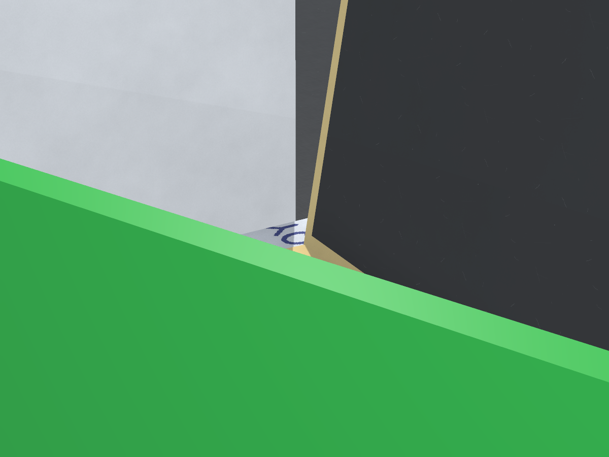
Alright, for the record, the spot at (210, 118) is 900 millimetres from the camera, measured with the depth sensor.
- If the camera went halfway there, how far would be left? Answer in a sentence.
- It works out to 450 millimetres.
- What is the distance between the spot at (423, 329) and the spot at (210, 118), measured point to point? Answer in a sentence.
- I get 627 millimetres.
